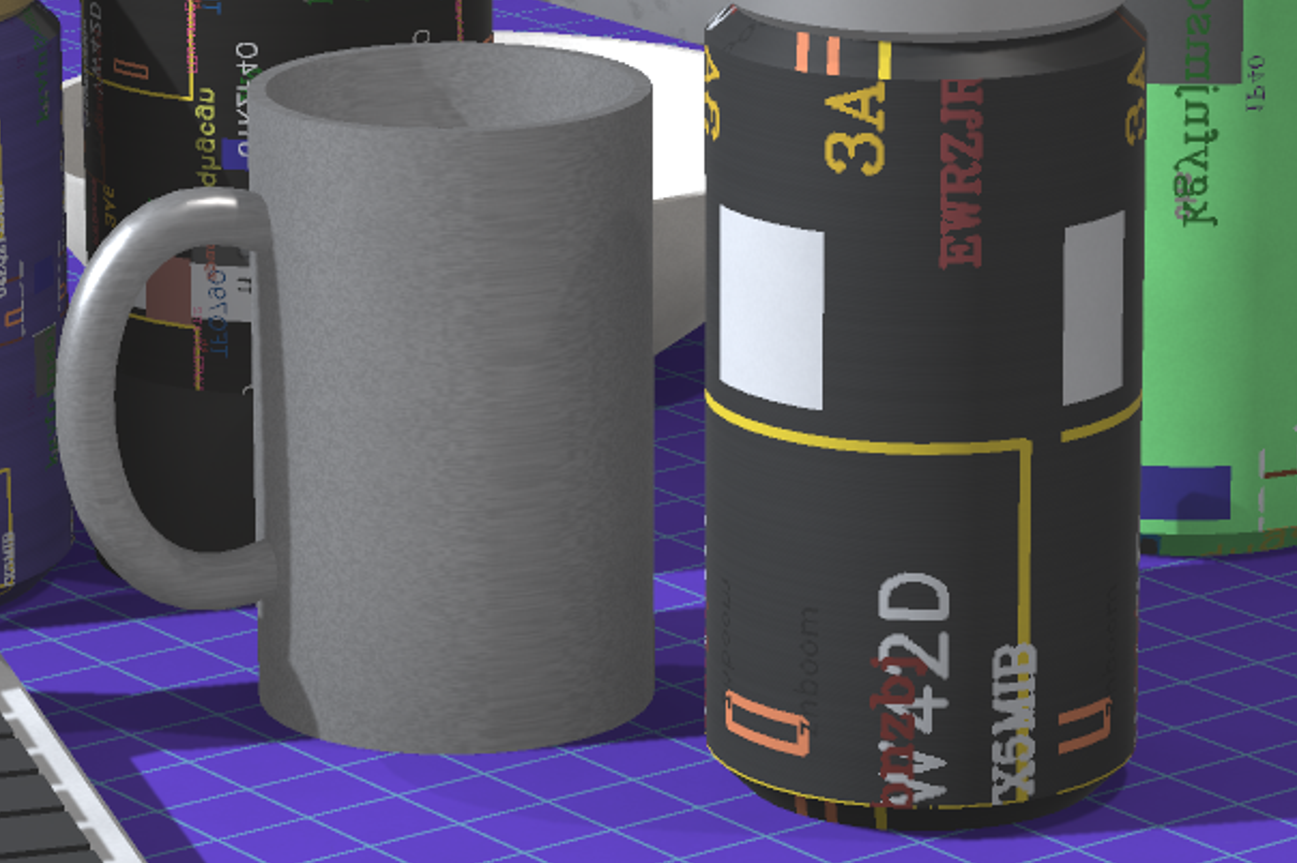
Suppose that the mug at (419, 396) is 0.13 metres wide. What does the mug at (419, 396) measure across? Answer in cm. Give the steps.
Real size = 13.0 cm (from the question)
Answer: 13.0 cm
